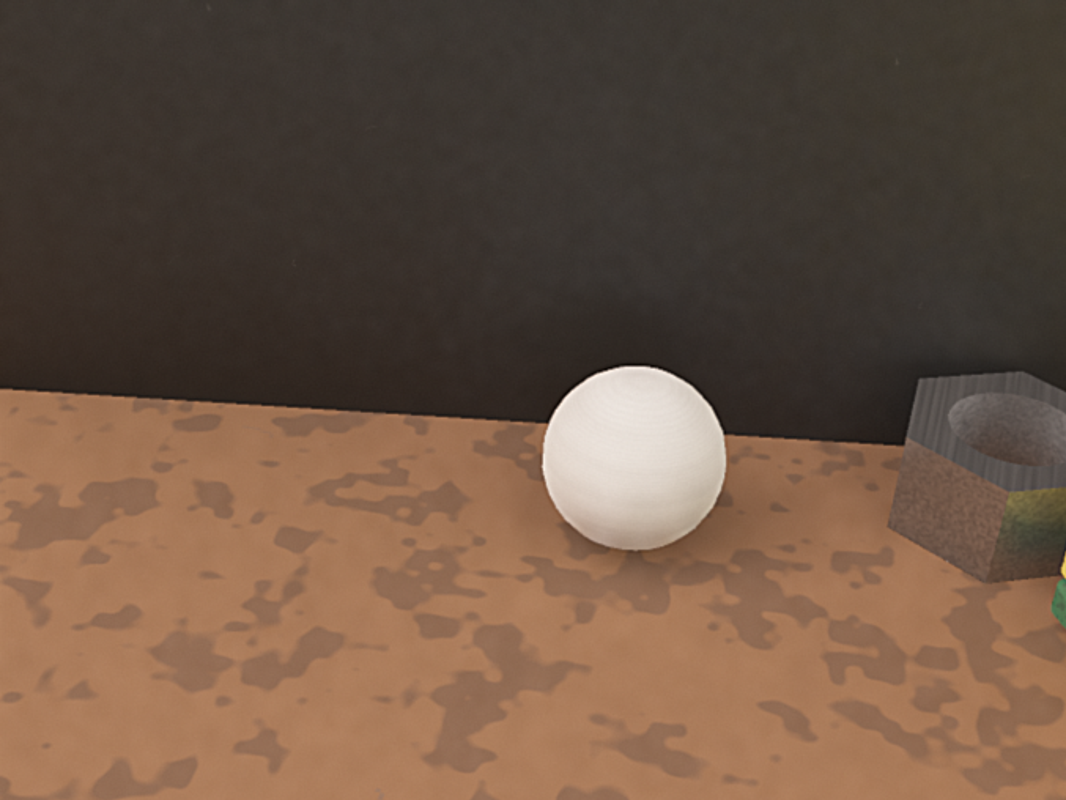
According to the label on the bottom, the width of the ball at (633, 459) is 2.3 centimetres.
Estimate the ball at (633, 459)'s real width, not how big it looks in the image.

2.3 centimetres

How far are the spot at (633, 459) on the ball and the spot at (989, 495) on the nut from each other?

4.7 centimetres

